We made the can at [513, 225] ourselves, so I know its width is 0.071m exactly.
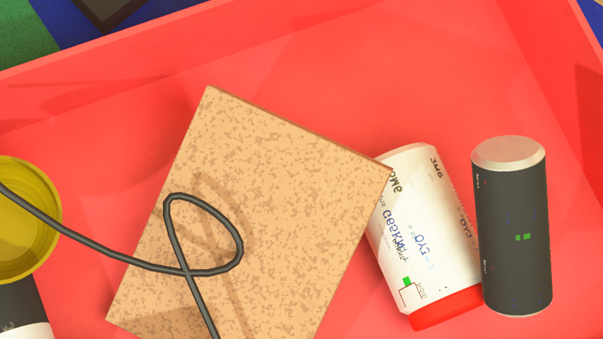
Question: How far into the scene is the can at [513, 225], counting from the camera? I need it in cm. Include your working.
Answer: Physical size = 7.1 cm (given)
Endpoints: (477, 228), (548, 224)
Apparent size = sqrt((548 - 477)**2 + (228 - 224)**2) = 71 px
Focal length ~ 1050 px
Depth = focal length * physical size / apparent size = 1050 * 7.1 / 71 = 105.0 cm
